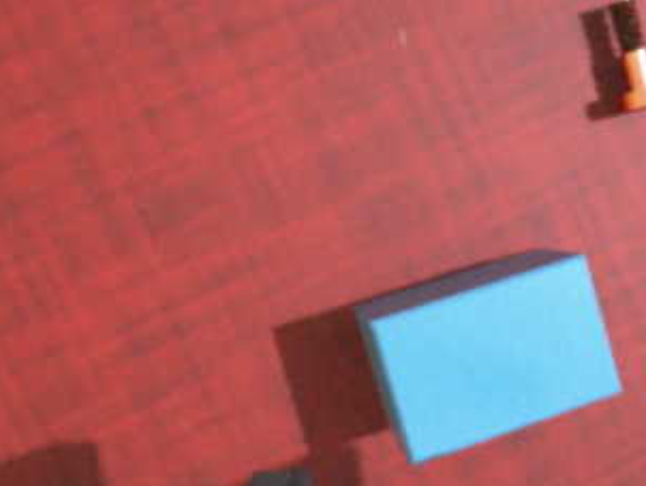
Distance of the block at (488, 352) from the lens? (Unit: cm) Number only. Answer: 13.6
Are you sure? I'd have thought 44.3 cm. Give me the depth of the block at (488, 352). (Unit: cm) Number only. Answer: 13.6
